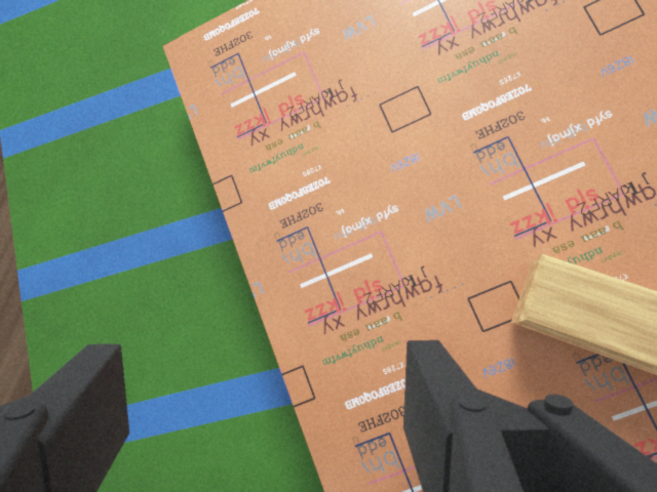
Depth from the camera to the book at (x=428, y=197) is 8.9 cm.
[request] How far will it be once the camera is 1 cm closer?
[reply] 7.9 cm.
